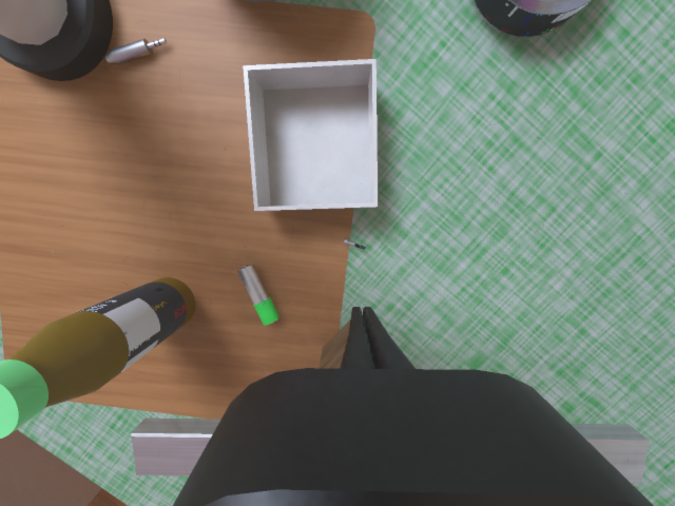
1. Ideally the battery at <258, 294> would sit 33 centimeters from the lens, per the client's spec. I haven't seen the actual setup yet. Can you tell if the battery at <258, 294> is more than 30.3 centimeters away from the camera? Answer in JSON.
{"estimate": false}
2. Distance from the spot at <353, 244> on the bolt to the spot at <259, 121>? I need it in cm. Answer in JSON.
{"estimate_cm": 11.4}
